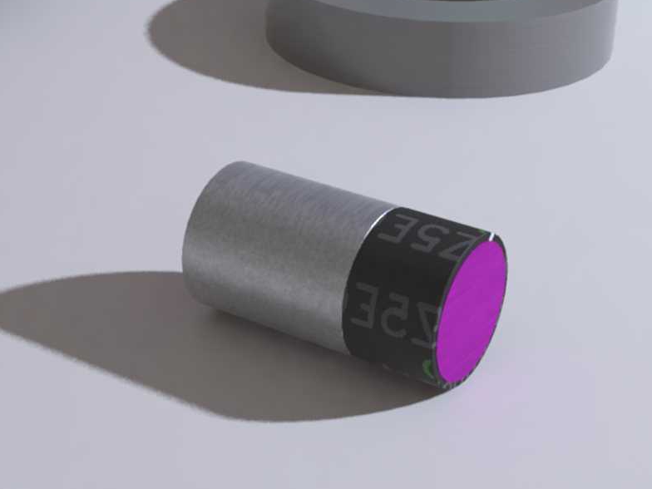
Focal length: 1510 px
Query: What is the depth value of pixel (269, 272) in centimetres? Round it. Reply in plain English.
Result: Somewhere near 31 cm.
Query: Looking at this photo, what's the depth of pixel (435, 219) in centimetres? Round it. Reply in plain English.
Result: That's 30 cm.
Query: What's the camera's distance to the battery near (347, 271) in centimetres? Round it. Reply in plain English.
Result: Estimated at 30 cm.
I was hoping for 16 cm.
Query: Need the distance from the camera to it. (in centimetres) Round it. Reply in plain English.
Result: I'd estimate 30 cm.
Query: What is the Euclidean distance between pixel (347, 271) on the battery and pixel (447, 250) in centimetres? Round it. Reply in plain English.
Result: My estimate is 2 cm.
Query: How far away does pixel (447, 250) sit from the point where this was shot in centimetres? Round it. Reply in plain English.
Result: Roughly 29 cm.
